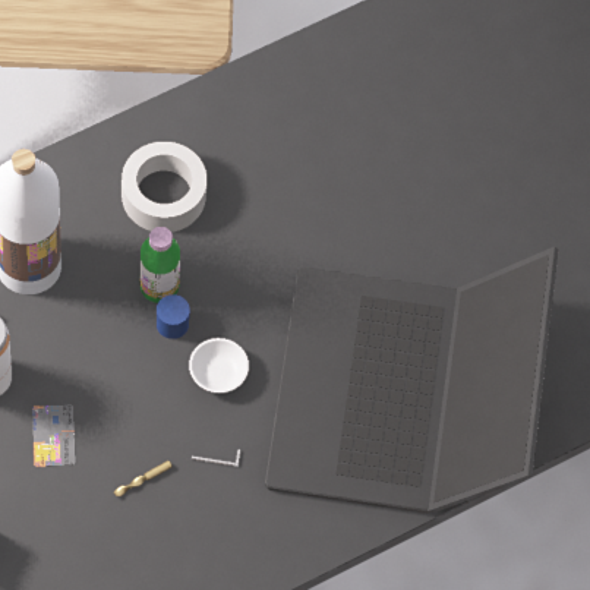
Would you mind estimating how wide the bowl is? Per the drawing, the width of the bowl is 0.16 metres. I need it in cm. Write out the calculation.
True size = 16.0 cm (as stated)
There's nothing to calculate: the width is 16.0 cm.
